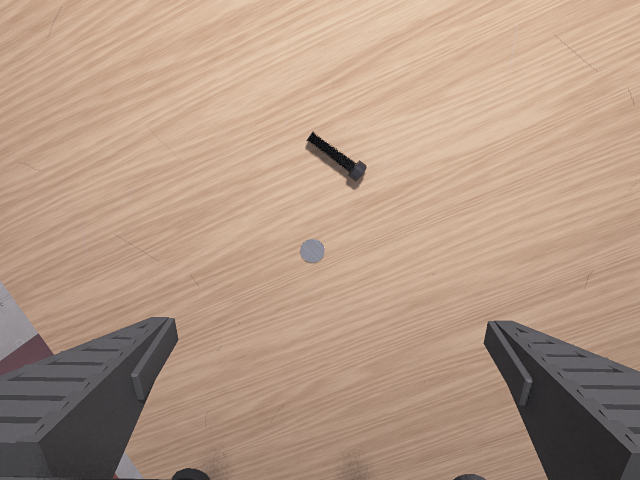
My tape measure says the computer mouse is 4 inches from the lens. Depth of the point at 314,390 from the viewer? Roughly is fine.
about 15 inches
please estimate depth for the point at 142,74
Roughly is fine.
about 11 inches
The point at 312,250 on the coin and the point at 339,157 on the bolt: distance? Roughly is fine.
about 3 inches
